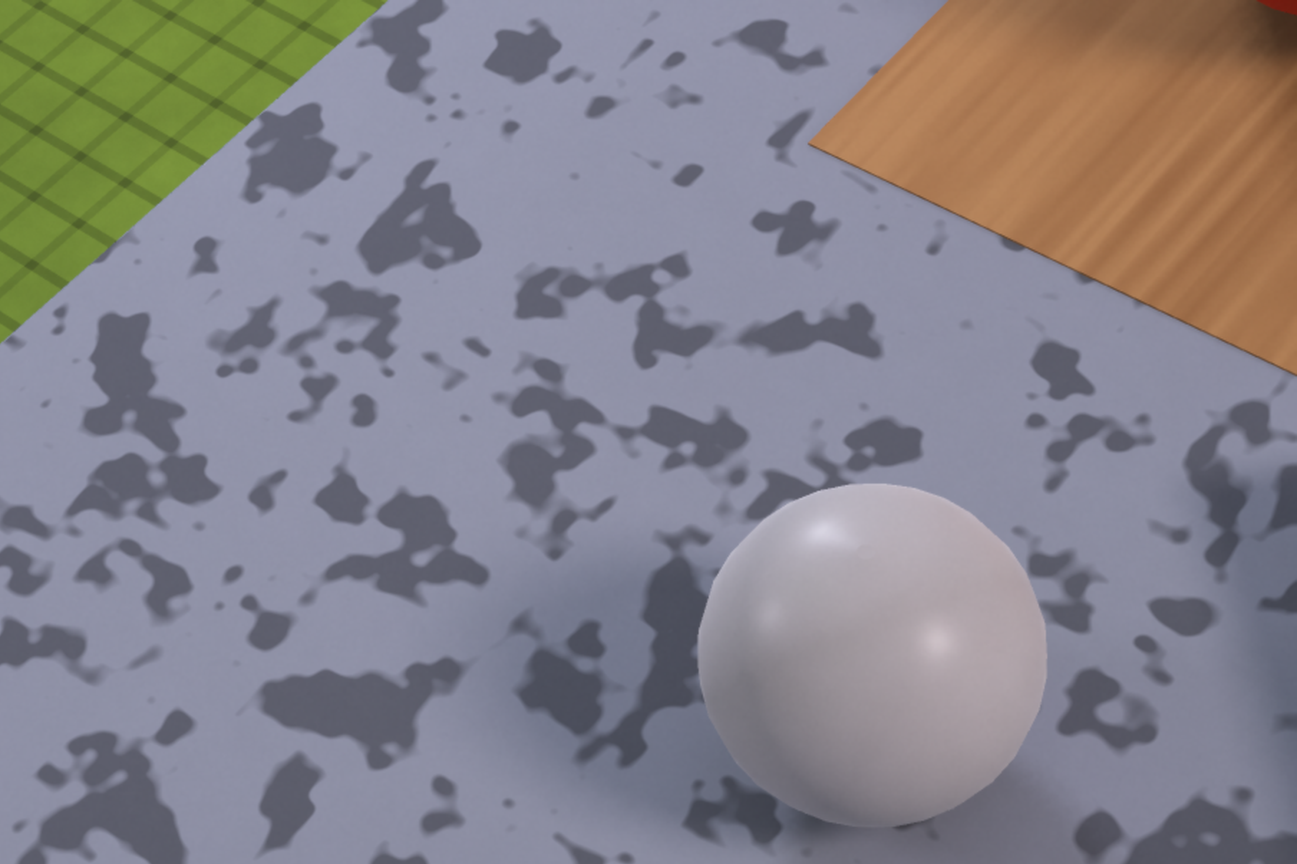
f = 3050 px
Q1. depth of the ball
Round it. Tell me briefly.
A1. Around 33 cm.

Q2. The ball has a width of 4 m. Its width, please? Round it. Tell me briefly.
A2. That 4 m doesn't fit this picture. I'd estimate 4 cm.

